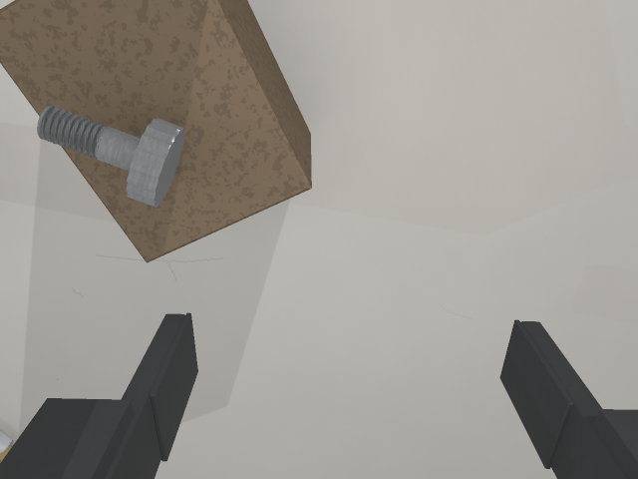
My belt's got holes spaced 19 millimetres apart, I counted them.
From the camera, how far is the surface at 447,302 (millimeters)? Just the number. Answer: 210
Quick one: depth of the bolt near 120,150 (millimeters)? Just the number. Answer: 98
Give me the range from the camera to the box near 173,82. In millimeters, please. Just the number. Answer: 105
